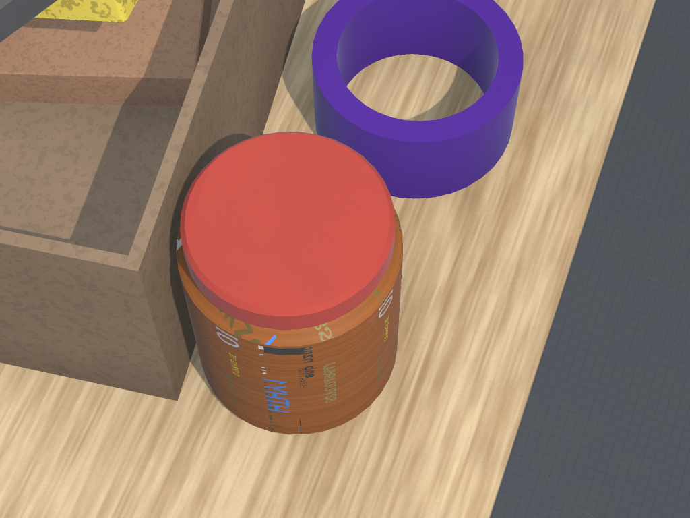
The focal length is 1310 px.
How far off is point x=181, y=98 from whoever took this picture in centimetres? About 65.3cm
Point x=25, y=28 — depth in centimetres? About 65.3cm
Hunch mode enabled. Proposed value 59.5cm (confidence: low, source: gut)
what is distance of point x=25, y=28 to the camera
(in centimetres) About 65.3cm
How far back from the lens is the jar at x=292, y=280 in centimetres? About 48.4cm
